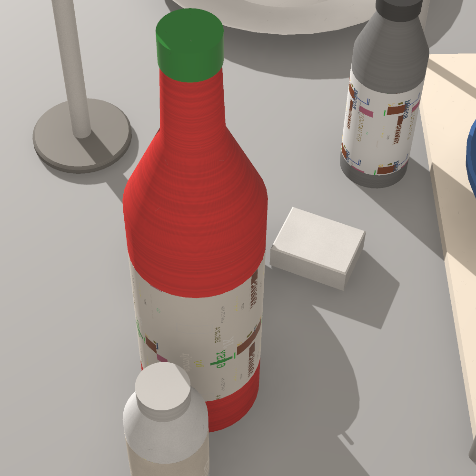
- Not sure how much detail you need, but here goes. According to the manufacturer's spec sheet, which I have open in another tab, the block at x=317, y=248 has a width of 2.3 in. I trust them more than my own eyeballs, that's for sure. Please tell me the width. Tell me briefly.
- 2.3 in
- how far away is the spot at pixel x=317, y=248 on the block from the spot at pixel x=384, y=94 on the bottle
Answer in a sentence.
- I get 4.5 in.
